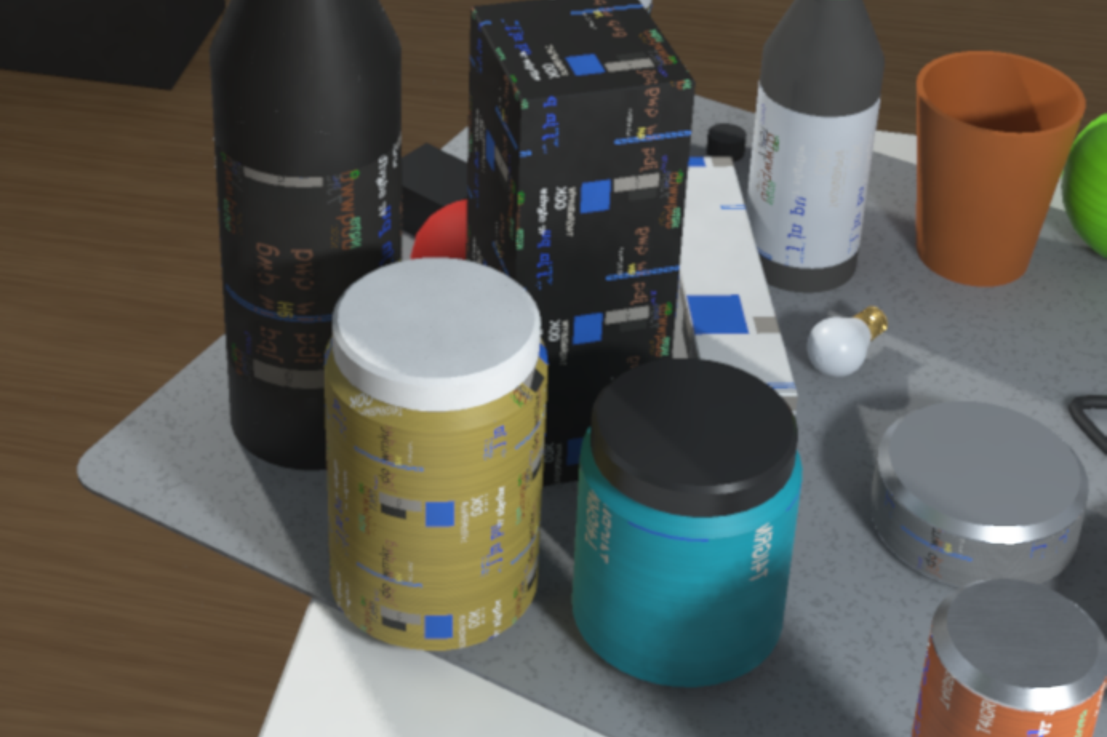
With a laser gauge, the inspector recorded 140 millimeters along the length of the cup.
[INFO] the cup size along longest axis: 140 millimeters.
